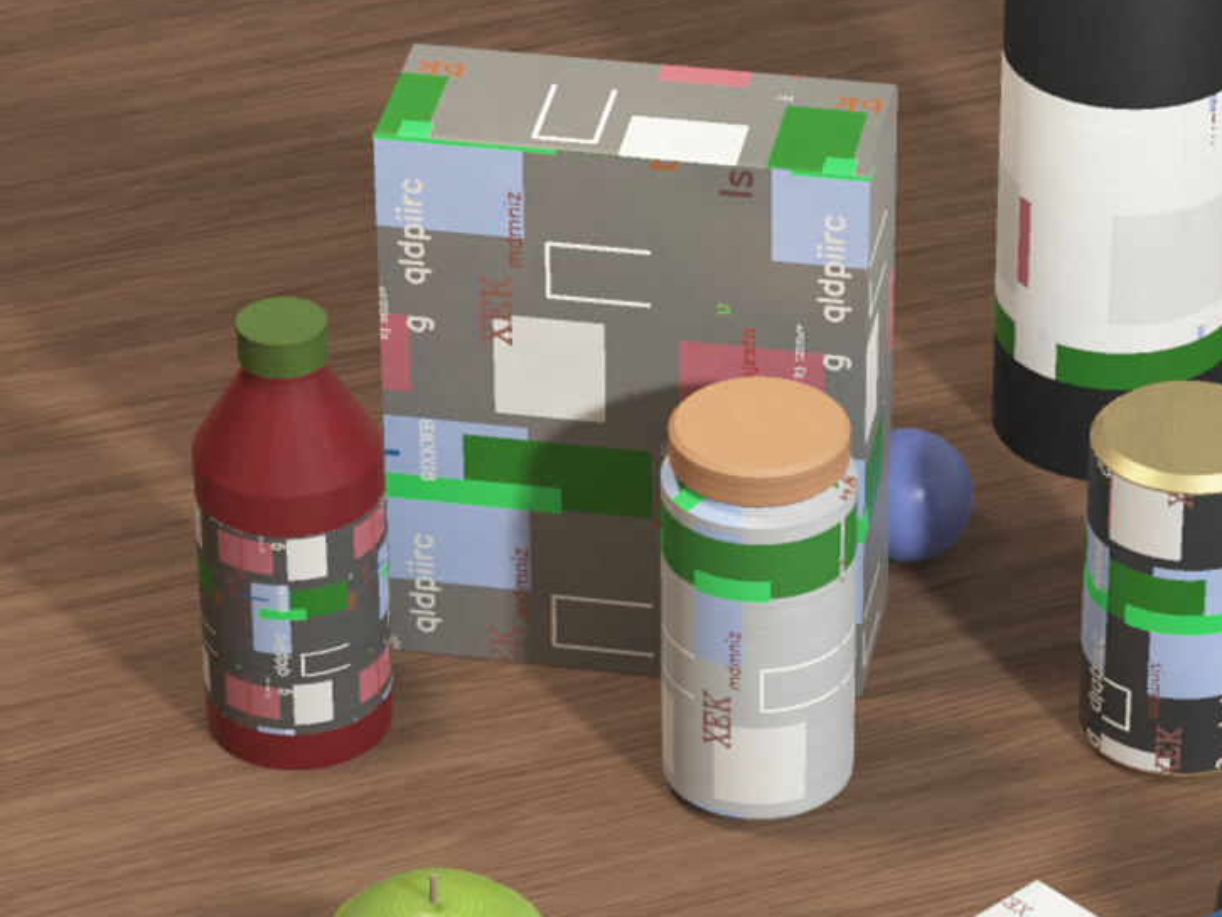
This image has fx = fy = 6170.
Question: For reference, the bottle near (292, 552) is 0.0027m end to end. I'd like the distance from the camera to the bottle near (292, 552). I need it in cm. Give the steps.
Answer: 0.0027m can't be right, so I'll go by the picture.
Physical span ~ 16.6 cm
Endpoints: (281, 297), (301, 768)
Span in pixels = sqrt((301 - 281)**2 + (768 - 297)**2) = 471 px
Depth = focal length * physical span / span in pixels = 6170 * 16.6 / 471 = 217.5 cm
